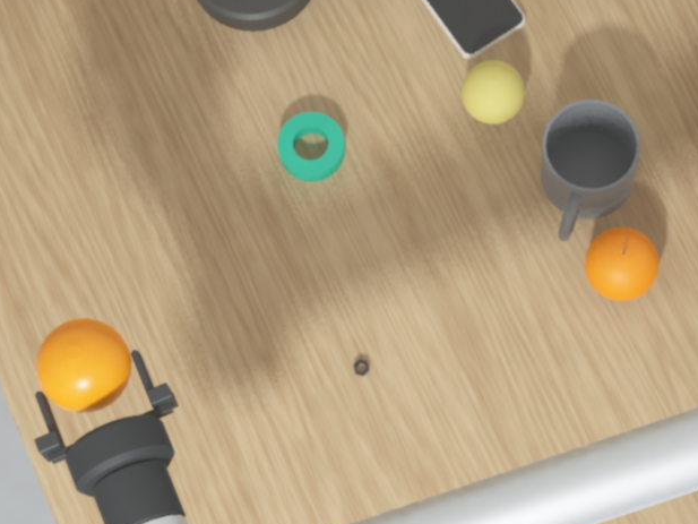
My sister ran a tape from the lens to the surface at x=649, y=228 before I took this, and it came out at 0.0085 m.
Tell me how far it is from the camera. I think there's been a mix-up: it looks like 2.1 m, not 0.0085 m.
